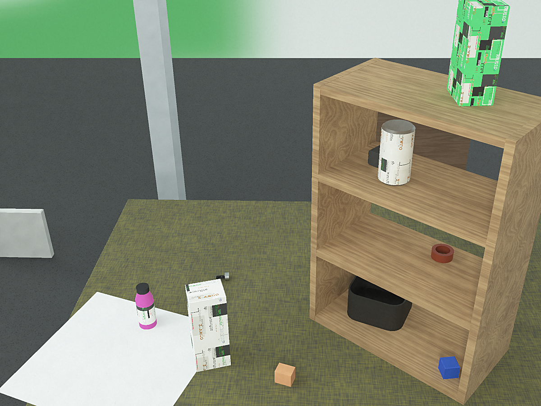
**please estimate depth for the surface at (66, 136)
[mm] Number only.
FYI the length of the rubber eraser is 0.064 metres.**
4281

